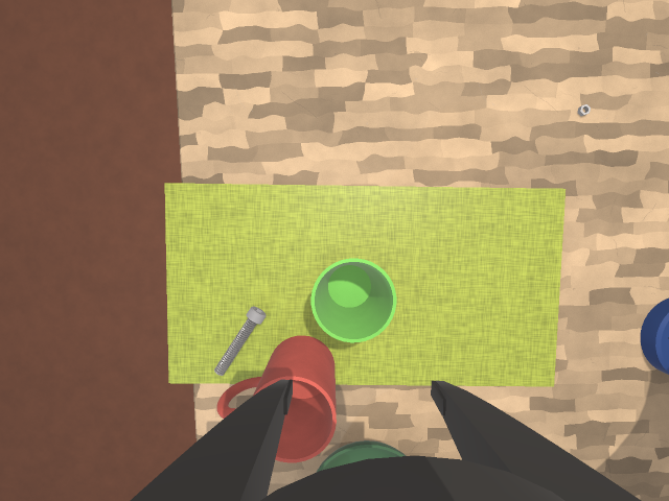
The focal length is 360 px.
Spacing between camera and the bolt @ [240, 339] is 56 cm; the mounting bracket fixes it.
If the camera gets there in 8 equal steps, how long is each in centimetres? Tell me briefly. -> That would be 7 centimeters.
